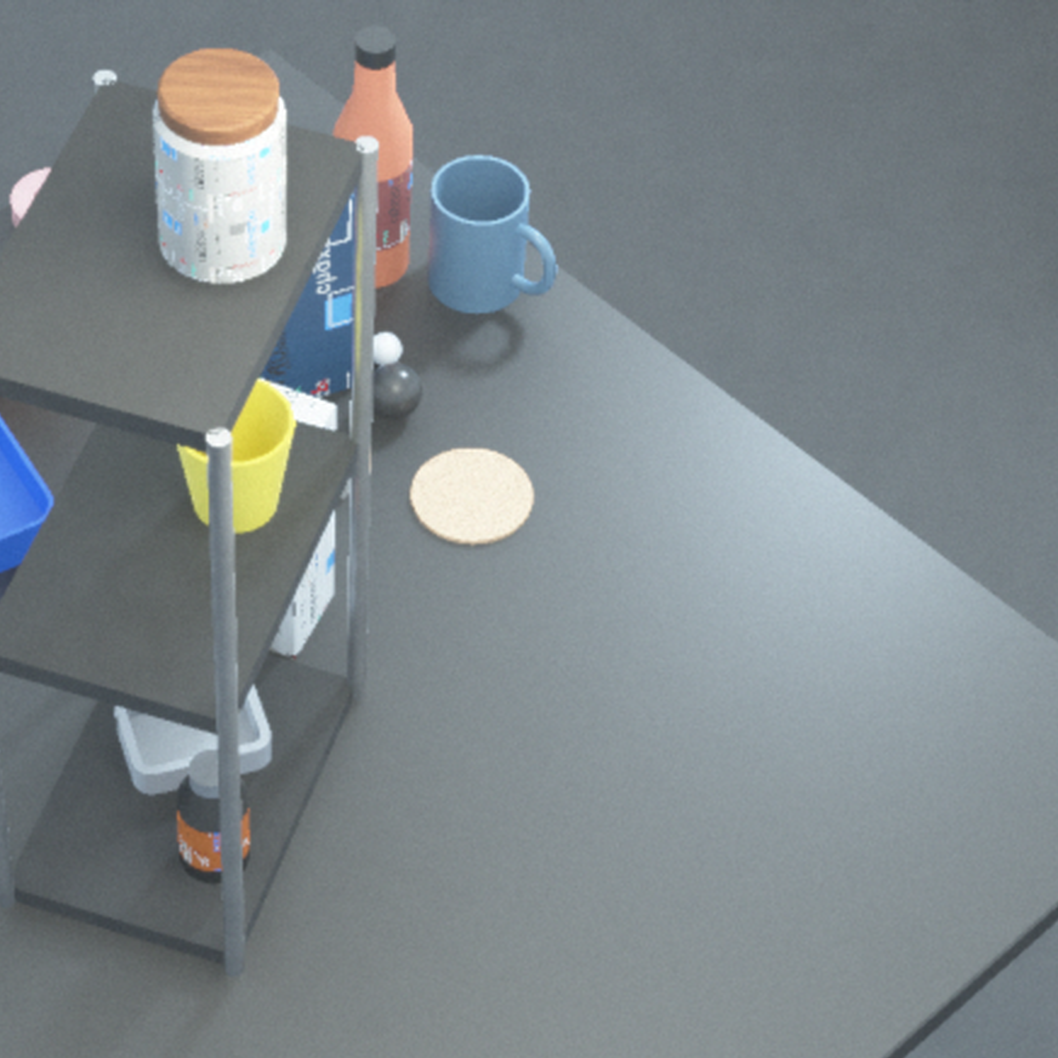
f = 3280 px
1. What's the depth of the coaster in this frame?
8 ft
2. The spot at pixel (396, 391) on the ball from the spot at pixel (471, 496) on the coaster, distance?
0.3 ft
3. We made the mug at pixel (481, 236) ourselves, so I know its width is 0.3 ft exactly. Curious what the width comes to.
0.3 ft
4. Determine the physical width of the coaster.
0.3 ft
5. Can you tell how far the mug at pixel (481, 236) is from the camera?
8.9 ft
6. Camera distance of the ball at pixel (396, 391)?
8.7 ft
